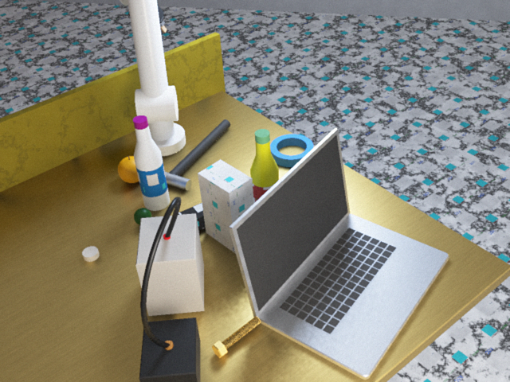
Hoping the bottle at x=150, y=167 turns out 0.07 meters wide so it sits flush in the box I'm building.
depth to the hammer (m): 1.55
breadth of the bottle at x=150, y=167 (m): 0.06
